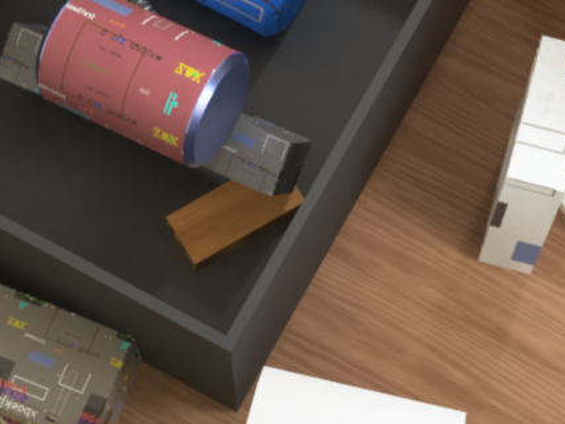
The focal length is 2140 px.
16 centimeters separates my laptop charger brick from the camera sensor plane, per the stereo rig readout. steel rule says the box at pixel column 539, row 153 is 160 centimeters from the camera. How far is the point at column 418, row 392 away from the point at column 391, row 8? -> Approx. 34 centimeters.
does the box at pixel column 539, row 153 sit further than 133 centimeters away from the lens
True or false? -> True.
